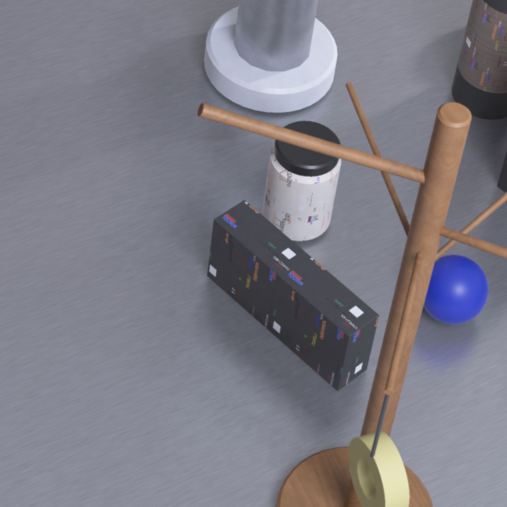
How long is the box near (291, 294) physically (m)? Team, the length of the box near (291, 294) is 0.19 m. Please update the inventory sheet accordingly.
0.19 m
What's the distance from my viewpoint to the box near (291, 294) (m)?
1.72 m
